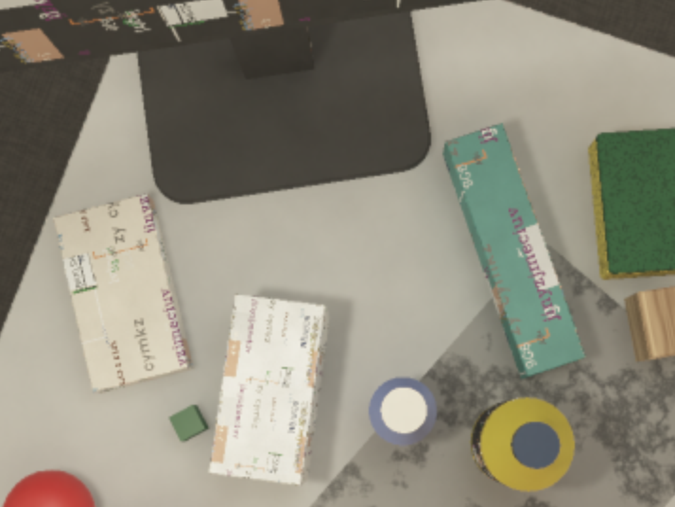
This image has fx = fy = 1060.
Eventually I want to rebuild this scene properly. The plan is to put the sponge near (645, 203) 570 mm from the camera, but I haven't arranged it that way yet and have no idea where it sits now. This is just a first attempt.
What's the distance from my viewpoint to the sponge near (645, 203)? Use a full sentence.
The camera sees the sponge near (645, 203) at a depth of 791 mm.
